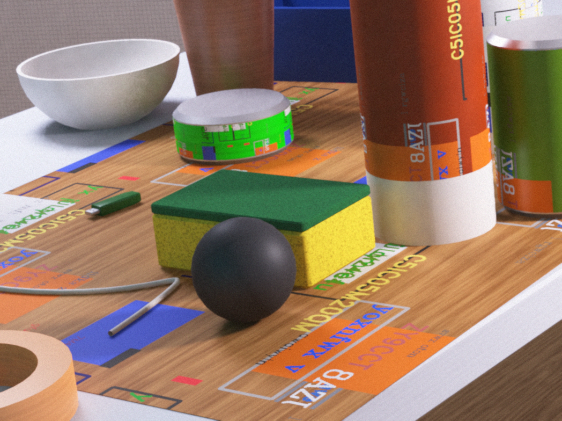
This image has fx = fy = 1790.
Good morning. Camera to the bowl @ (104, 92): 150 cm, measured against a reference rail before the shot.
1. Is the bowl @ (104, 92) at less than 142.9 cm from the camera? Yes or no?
No
